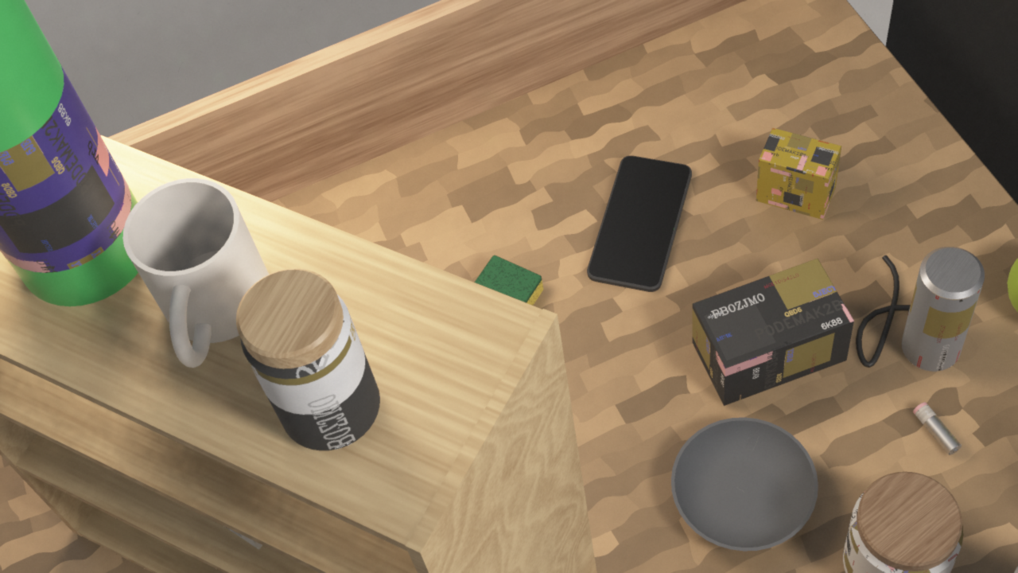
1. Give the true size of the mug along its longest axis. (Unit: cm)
10.2
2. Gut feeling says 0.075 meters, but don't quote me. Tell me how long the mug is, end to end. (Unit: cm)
10.2
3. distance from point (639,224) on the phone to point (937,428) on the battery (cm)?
34.8
